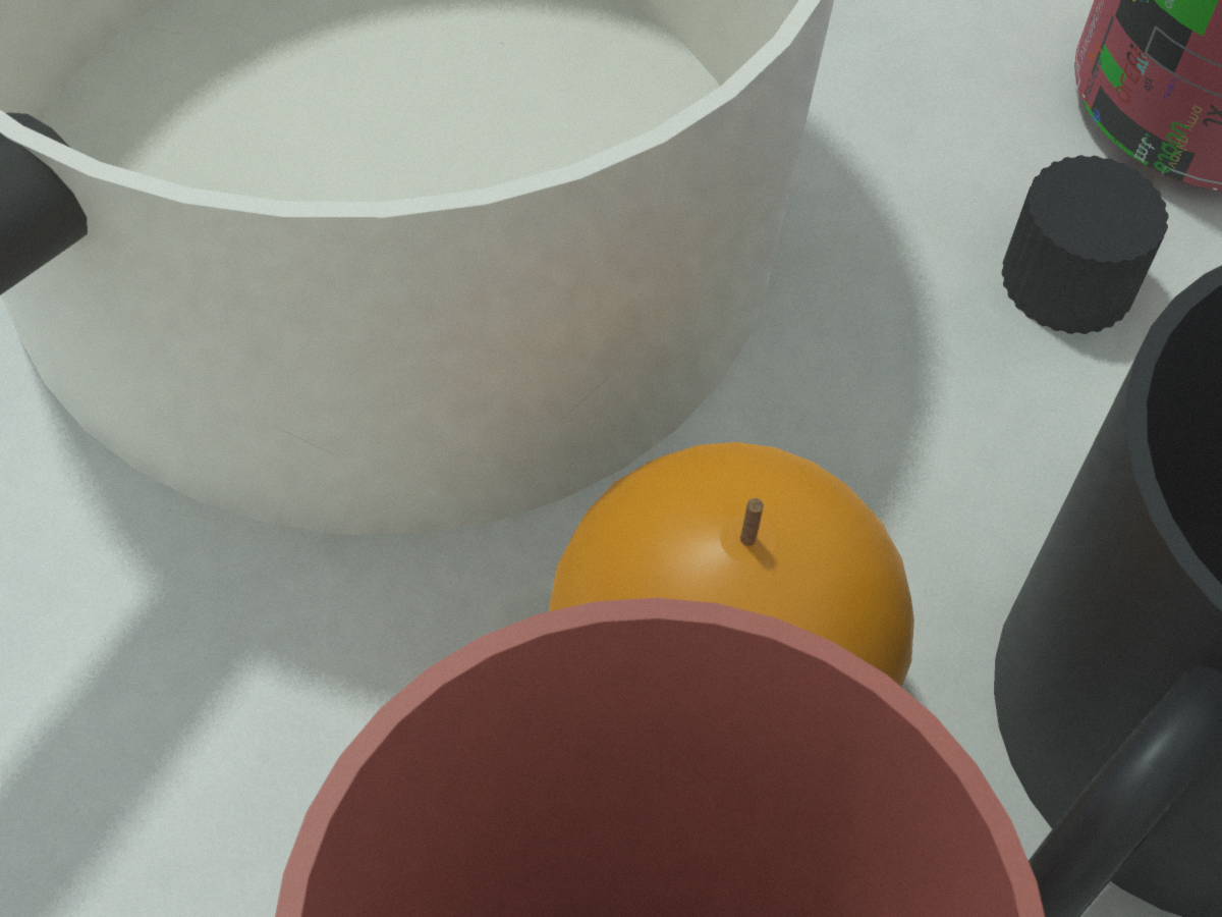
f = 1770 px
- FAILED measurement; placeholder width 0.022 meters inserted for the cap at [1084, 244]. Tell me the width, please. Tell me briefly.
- Somewhere near 0.028 meters.
